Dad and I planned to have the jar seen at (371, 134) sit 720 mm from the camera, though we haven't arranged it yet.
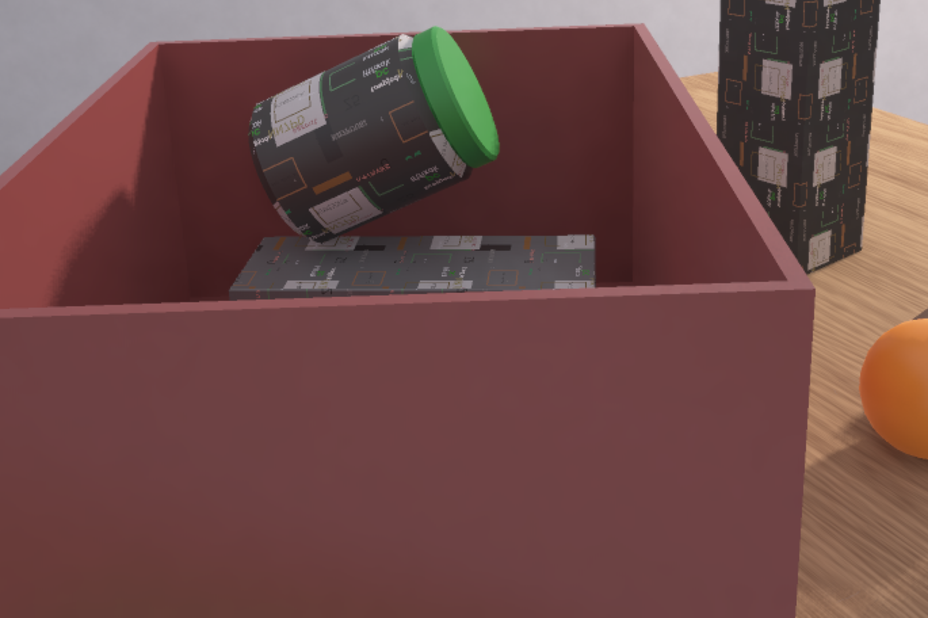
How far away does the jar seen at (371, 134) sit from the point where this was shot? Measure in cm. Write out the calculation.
Real span ≈ 13.0 cm
Edges: (265, 187), (478, 85)
Apparent span = sqrt((478 - 265)^2 + (187 - 85)^2) = 236 px
Focal length ≈ 1240 px
Depth = focal length * real span / apparent span = 1240 * 13.0 / 236 = 68.3 cm
